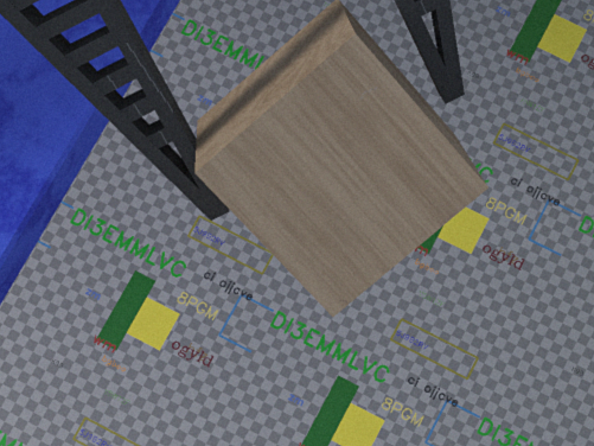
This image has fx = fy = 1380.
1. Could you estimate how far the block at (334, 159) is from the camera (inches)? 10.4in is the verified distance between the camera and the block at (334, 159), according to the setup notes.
10.4in
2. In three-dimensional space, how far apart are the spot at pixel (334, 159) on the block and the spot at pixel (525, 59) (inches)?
45.9in
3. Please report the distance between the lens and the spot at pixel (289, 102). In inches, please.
10.2in
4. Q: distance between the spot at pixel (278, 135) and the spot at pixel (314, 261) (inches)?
1in
